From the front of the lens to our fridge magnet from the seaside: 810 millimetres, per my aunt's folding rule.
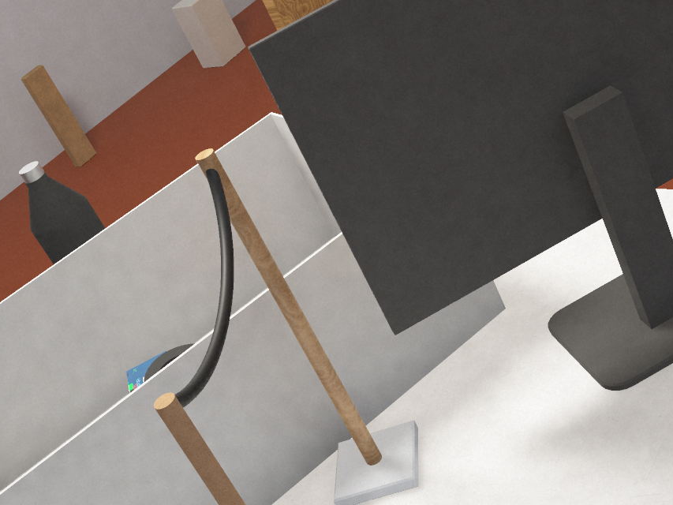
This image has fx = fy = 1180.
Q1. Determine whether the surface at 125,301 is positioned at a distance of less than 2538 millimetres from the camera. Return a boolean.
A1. true

